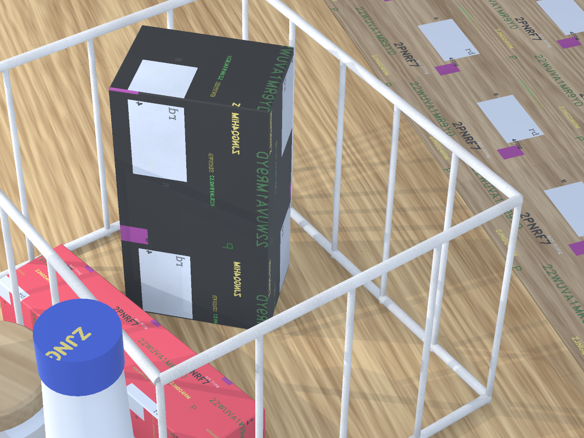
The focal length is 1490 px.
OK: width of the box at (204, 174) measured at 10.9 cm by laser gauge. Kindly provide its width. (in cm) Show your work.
Real span = 10.9 cm (given)
Answer: 10.9 cm
